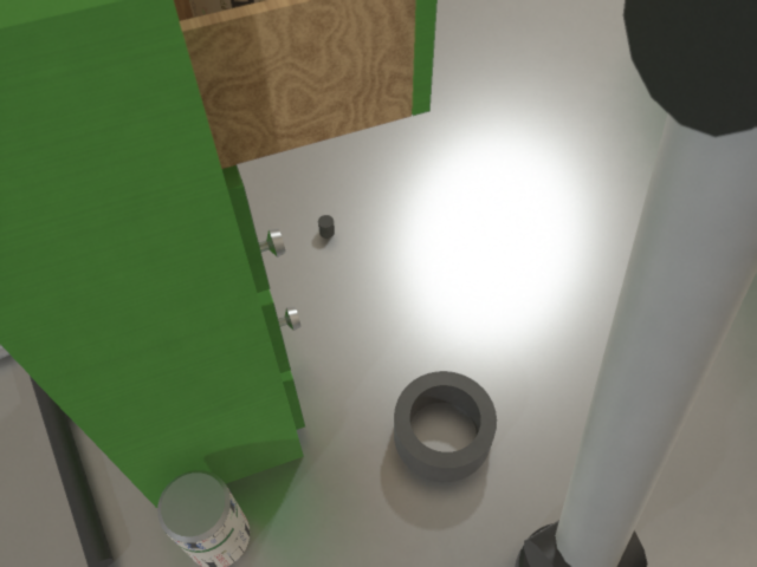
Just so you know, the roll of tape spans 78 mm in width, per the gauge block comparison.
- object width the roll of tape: 78 mm
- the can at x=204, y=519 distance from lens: 485 mm
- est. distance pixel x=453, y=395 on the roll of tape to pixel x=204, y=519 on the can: 220 mm
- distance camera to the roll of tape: 604 mm
